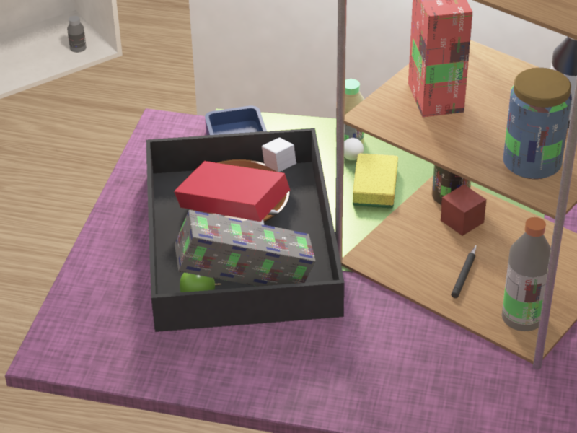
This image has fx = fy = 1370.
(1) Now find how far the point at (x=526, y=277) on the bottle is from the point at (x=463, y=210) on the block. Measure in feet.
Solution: 0.8 ft.
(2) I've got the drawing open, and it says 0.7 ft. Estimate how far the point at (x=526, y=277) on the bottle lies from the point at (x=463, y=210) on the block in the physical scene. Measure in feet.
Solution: 0.7 ft.
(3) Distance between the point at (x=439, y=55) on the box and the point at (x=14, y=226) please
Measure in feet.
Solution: 4.6 ft.
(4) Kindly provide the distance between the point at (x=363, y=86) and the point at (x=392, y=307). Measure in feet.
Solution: 2.3 ft.
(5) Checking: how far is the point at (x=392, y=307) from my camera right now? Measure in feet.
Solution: 6.2 ft.
